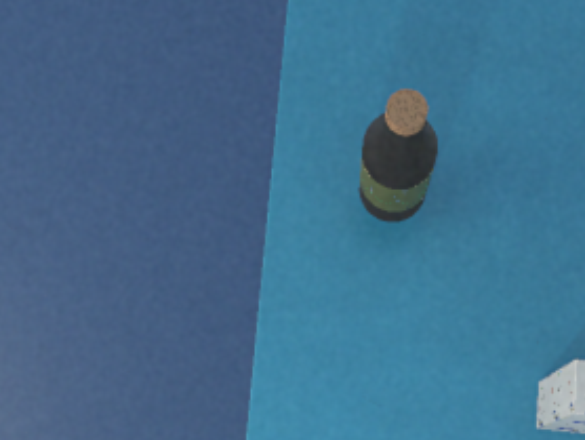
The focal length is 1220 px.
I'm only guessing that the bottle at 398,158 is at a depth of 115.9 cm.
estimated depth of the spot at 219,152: 174.6 cm
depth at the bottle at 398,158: 93 cm
